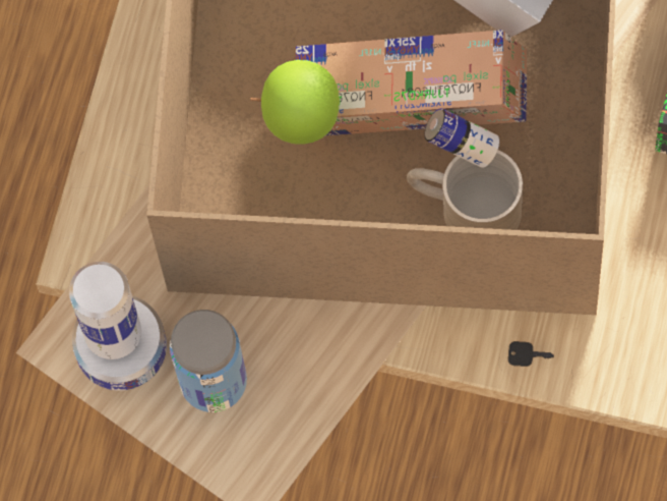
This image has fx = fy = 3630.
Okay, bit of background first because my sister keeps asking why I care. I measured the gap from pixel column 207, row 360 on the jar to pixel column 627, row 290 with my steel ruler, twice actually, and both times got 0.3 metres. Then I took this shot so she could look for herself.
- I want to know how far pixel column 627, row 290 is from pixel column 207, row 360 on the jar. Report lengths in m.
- 0.3 metres
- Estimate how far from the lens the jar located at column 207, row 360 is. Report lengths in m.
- 2.33 metres
